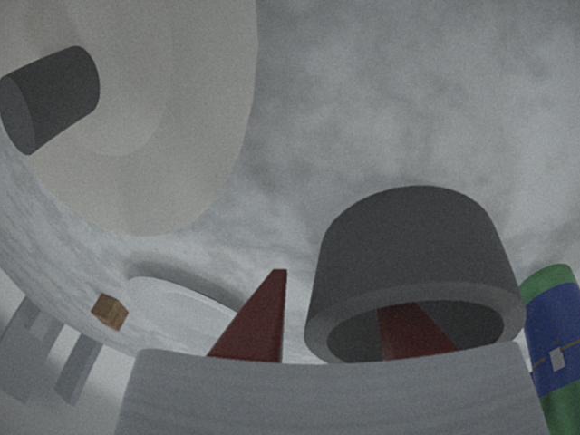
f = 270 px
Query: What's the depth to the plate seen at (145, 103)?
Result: roughly 9.9 cm
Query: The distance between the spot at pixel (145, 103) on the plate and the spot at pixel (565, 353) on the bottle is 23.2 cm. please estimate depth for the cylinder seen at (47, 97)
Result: roughly 6.9 cm
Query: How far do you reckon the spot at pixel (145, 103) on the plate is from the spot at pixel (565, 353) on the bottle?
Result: 23.2 cm
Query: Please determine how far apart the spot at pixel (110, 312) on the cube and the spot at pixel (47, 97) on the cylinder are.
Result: roughly 28.3 cm
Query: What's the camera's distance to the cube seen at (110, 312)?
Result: roughly 26.8 cm
